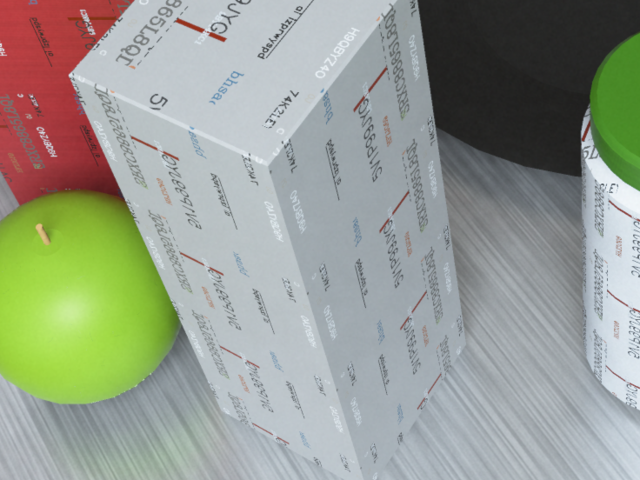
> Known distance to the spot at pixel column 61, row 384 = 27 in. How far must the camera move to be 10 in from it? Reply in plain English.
It works out to 17 in.
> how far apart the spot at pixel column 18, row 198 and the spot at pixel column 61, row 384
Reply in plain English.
Straight line: 6 in.
